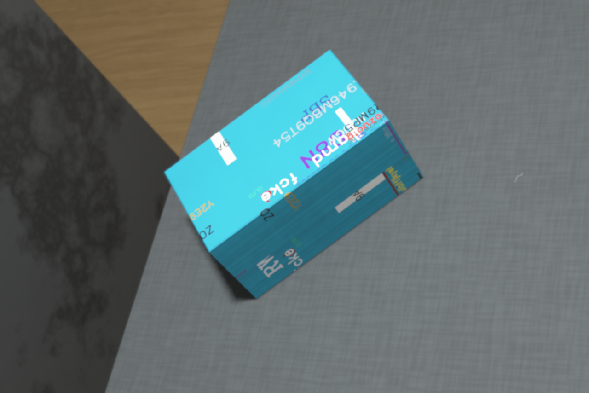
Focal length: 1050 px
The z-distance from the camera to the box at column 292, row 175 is 0.634 meters.
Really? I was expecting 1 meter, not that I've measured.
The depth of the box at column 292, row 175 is 0.634 meters.
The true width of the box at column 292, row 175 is 0.134 meters.
